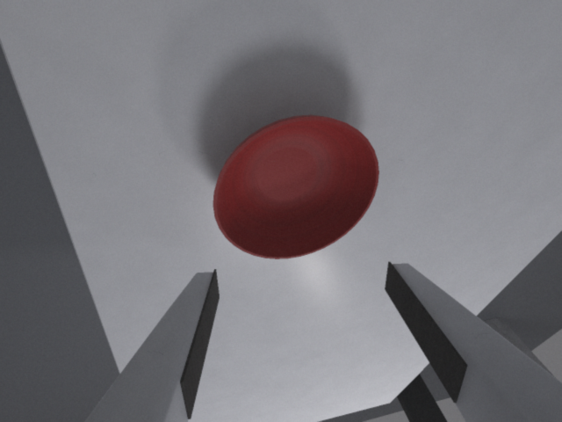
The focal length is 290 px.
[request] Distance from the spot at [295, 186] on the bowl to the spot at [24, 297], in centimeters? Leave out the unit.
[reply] 150.1
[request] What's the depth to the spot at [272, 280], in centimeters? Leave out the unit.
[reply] 42.9
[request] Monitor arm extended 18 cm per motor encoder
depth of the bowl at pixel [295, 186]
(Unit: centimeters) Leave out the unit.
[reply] 32.5
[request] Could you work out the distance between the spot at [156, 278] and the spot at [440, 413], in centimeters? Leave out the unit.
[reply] 229.9
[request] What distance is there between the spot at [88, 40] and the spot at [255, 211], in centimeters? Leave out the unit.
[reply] 20.2
